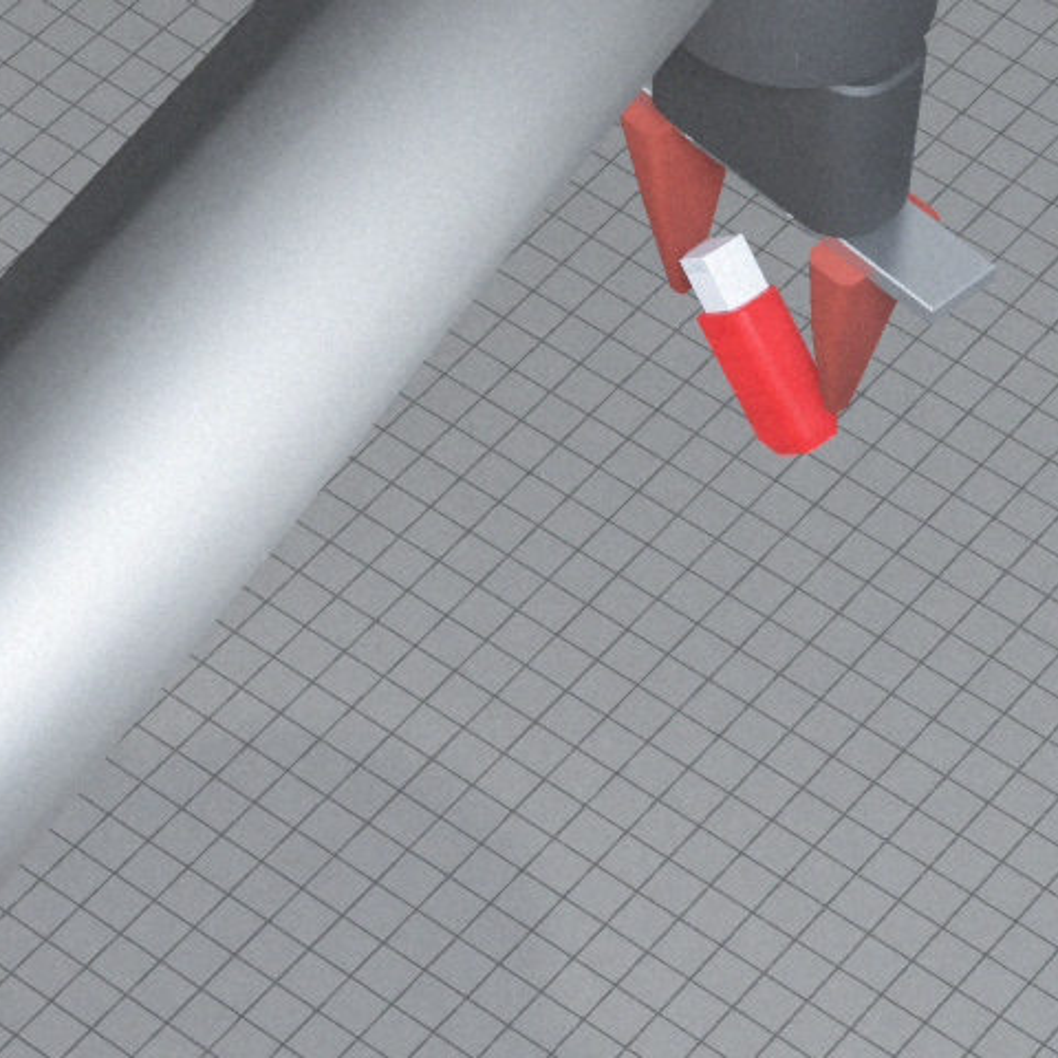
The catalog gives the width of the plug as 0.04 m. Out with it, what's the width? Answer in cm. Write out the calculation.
Actual span ≈ 4.0 cm (as stated)
No estimate is needed, so the answer is 4.0 cm.
